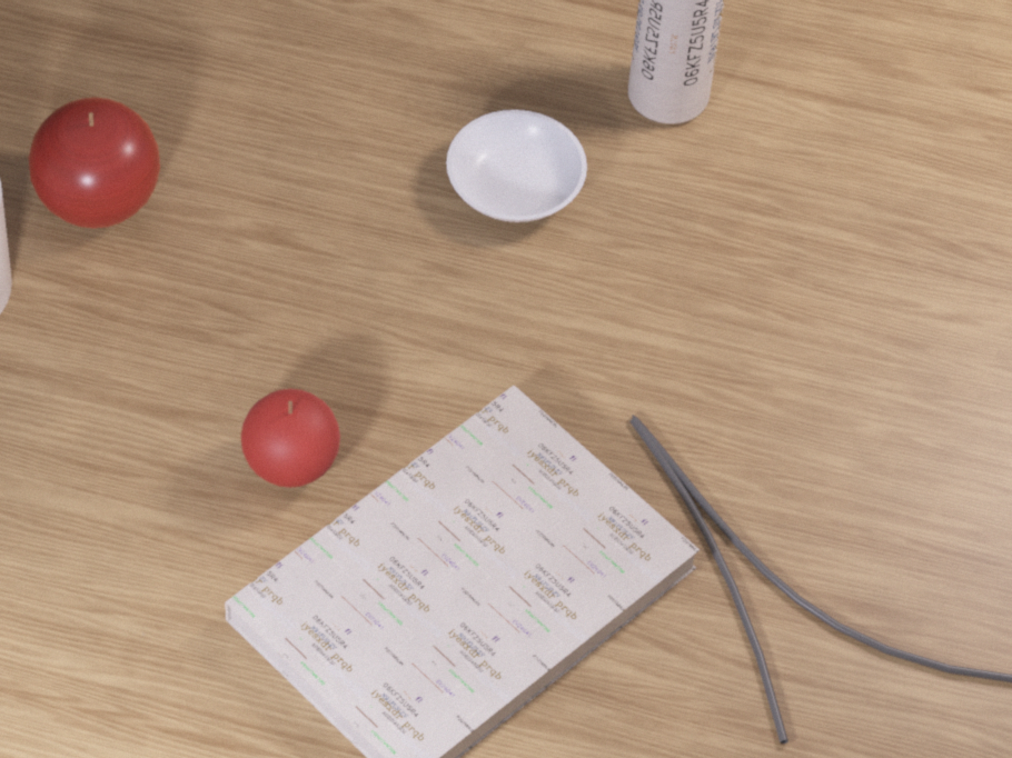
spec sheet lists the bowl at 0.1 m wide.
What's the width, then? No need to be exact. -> 0.1 m
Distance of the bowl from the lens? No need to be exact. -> 2.6 m
